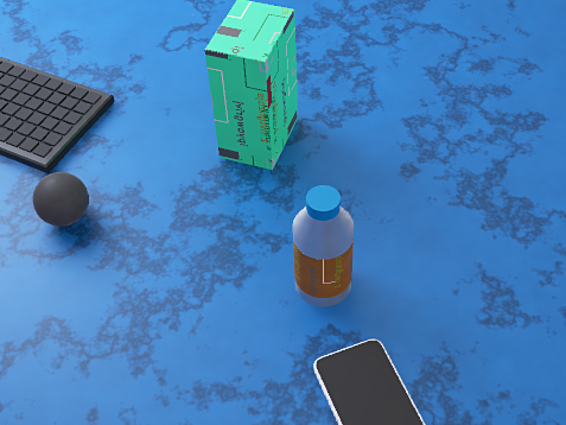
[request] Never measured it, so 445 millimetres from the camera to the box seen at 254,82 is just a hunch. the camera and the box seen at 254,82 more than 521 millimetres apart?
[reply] yes
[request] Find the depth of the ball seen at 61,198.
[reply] It's about 830 millimetres away.
